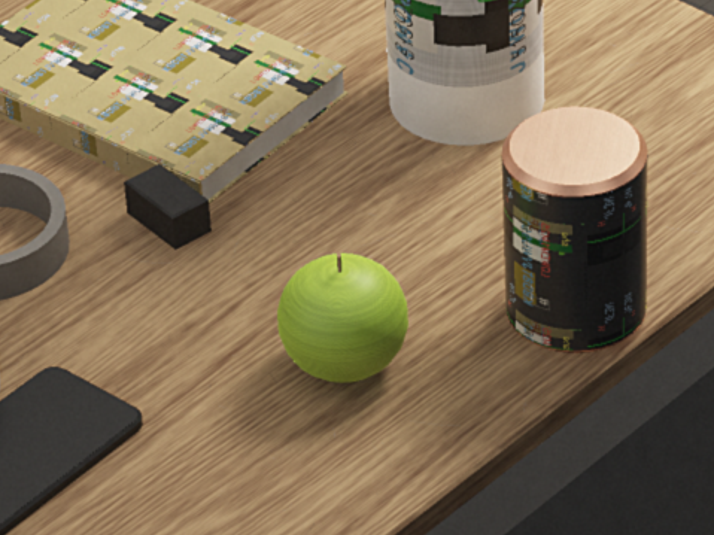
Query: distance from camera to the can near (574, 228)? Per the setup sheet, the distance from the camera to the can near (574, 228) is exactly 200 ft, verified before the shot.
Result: I think there's been a mix-up: it looks like 6 ft, not 200 ft.
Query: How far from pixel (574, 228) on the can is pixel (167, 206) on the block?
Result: 0.8 ft
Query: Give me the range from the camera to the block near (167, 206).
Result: 6.4 ft
